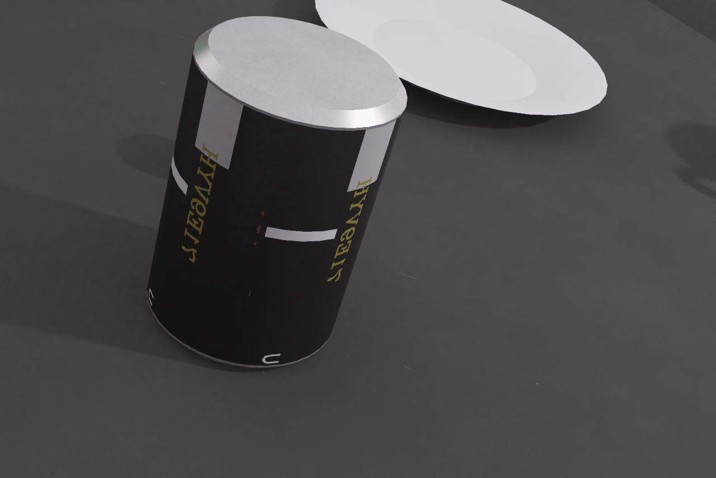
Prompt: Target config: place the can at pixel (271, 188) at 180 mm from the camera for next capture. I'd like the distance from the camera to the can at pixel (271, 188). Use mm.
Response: 327 mm

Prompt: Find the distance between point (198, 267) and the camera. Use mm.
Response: 351 mm

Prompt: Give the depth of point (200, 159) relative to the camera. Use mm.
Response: 334 mm

